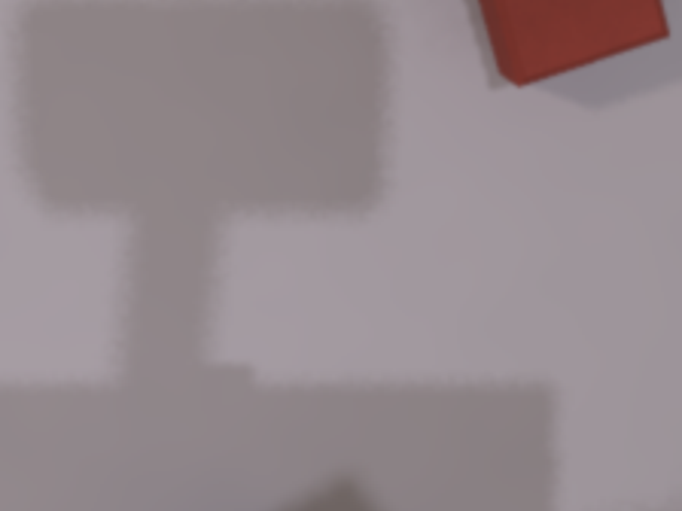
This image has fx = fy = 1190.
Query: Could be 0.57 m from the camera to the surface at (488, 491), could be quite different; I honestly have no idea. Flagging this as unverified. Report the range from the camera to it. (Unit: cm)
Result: 24.2 cm
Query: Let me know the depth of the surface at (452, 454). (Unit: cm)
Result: 24 cm
